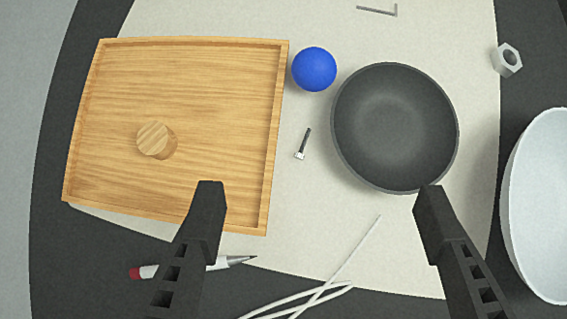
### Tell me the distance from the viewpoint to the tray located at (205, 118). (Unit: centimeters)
27.8 cm

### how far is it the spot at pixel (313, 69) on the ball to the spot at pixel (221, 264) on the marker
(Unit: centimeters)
17.6 cm

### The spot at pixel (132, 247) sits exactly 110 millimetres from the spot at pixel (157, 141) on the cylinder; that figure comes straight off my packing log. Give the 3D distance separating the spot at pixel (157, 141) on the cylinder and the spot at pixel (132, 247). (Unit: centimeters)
11 cm

